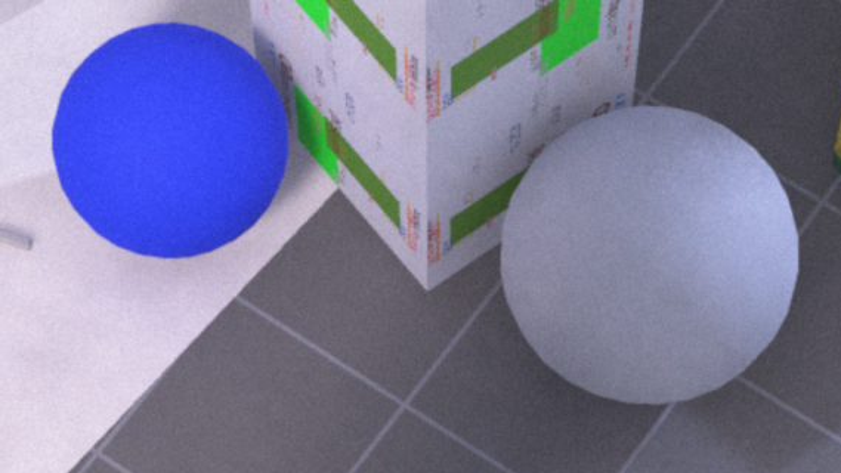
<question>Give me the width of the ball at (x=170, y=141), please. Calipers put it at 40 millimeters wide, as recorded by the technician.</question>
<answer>40 millimeters</answer>
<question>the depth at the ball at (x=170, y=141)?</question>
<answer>Approx. 540 millimeters</answer>
